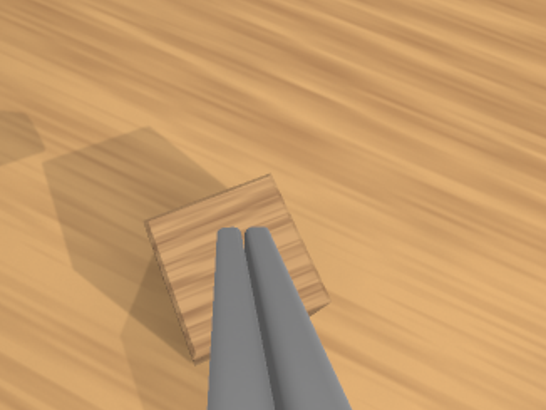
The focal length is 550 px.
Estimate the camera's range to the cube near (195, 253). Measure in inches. 6.6in
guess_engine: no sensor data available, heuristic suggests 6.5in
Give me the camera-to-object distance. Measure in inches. 6.6in
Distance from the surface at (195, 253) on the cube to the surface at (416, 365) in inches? 3.7in
